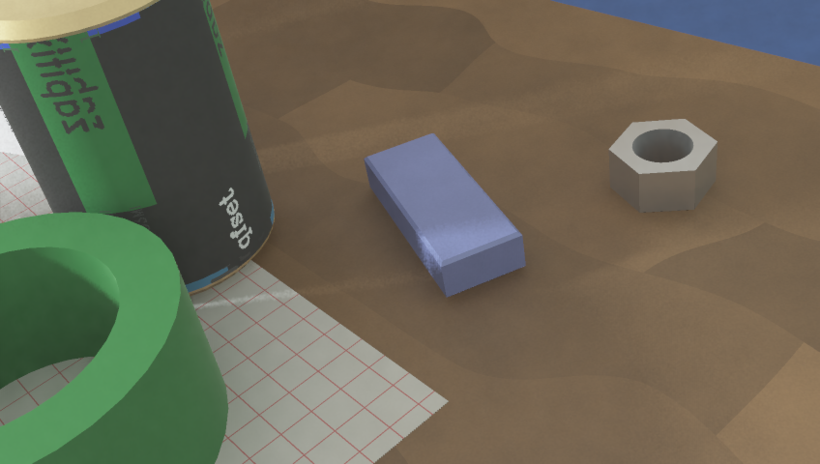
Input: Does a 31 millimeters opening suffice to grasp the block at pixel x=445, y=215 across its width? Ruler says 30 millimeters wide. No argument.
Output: yes
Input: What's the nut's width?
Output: approx. 35 millimeters
